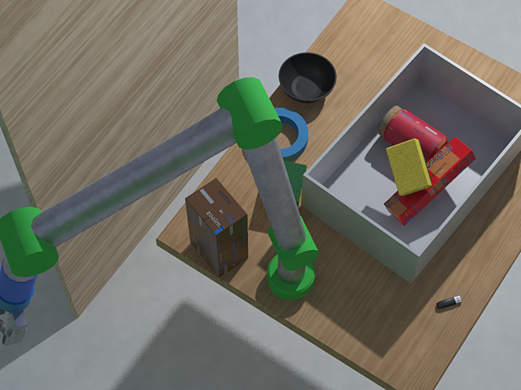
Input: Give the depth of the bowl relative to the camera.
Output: 2.3 m
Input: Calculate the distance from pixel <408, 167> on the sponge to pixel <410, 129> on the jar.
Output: 0.11 m
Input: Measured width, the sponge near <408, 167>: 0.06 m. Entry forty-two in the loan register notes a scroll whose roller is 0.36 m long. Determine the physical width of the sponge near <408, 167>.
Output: 0.06 m
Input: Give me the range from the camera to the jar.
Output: 2.04 m
